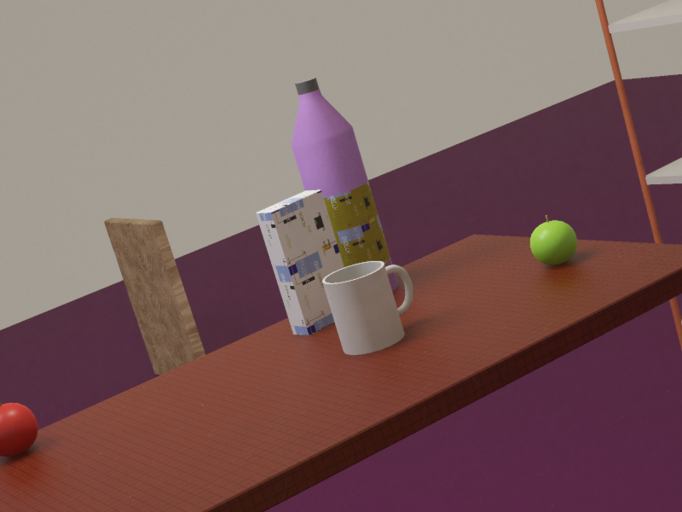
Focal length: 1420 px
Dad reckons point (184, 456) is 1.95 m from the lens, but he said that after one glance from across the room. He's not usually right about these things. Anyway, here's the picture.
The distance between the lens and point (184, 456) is 1.55 m.
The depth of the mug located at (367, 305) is 1.71 m.
